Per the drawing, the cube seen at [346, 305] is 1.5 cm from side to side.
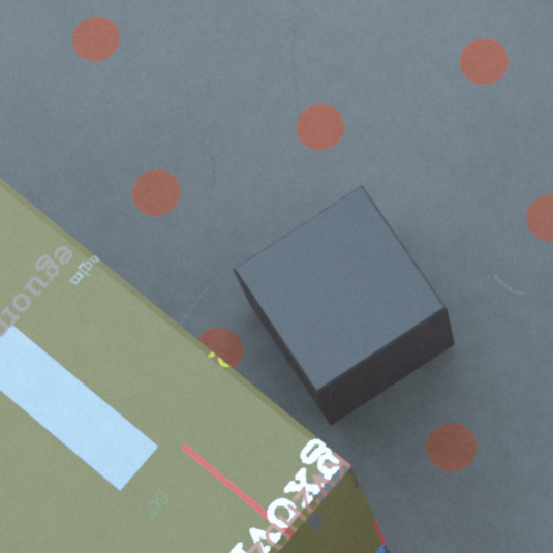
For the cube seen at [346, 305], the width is 1.5 cm.
